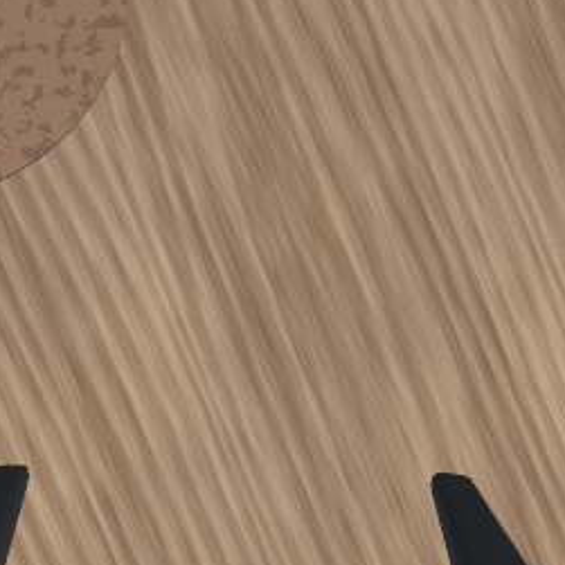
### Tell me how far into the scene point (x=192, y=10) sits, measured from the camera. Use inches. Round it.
7 inches

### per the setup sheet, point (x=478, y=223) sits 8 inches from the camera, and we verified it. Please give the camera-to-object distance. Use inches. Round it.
8 inches

